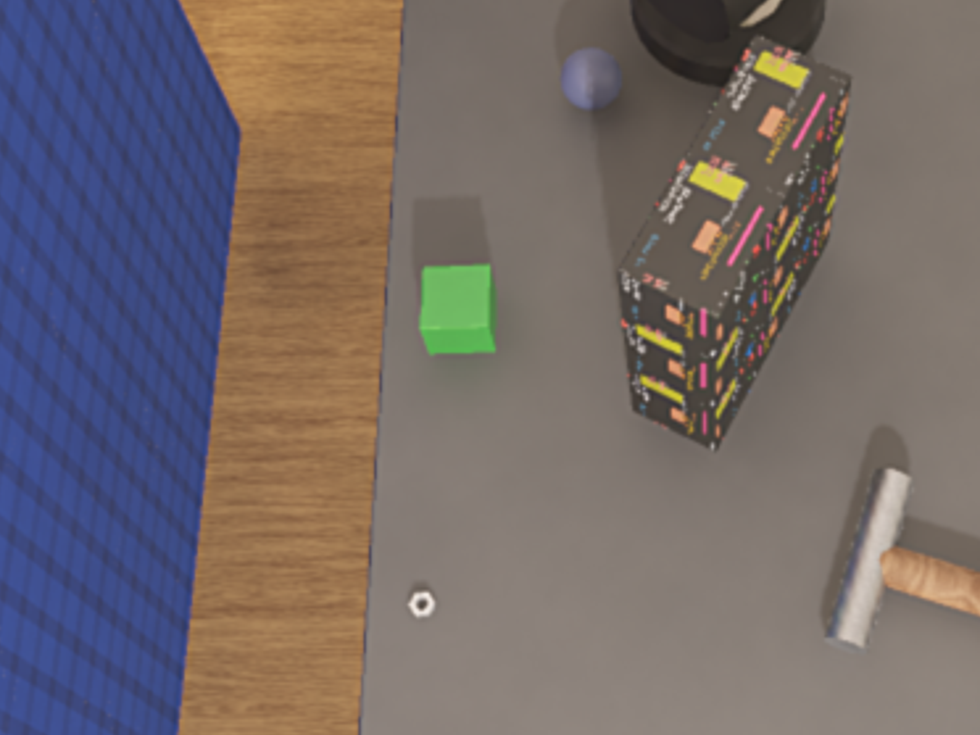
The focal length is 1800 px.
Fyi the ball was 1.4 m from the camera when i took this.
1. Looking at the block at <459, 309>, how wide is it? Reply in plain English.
0.052 m
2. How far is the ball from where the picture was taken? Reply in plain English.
That's 1.4 m.
